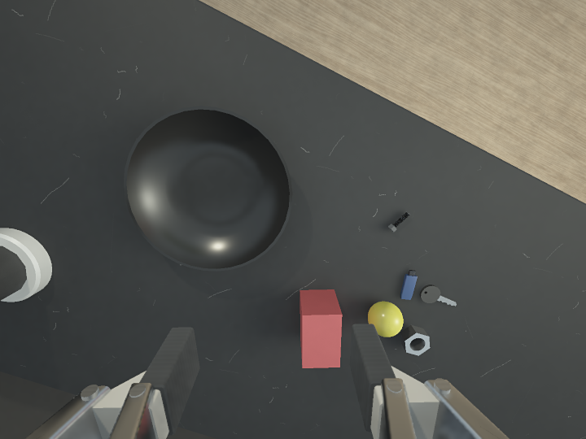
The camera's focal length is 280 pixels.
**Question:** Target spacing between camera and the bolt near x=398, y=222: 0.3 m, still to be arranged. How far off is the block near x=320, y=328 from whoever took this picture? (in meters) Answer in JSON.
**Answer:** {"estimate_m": 0.32}

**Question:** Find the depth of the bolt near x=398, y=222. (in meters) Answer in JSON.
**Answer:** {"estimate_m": 0.337}

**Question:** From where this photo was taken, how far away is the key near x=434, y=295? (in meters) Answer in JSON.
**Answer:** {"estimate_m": 0.369}

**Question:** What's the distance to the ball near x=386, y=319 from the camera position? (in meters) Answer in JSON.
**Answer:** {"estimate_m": 0.337}

